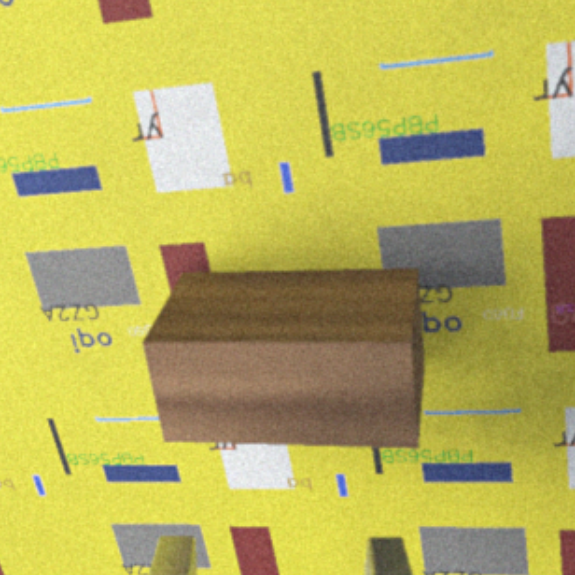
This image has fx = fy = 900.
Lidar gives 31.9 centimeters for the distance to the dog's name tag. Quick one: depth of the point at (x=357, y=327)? 12 centimeters
